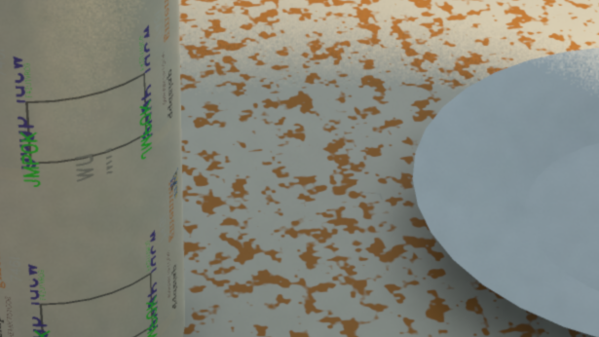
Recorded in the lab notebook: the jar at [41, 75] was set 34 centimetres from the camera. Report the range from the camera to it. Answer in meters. 0.34 meters
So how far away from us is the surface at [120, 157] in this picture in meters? 0.355 meters
